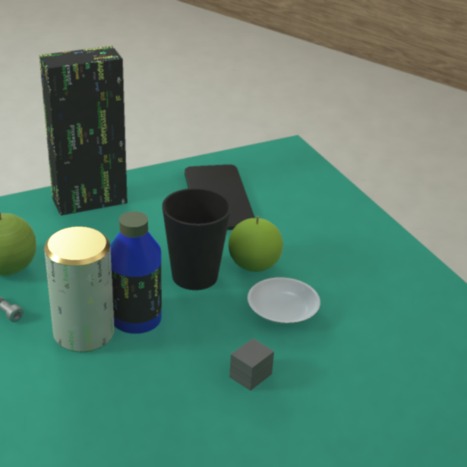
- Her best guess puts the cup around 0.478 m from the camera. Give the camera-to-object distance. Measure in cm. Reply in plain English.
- The depth is 98.5 cm.
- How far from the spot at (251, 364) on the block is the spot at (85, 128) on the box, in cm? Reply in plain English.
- Looks like 39.3 cm.
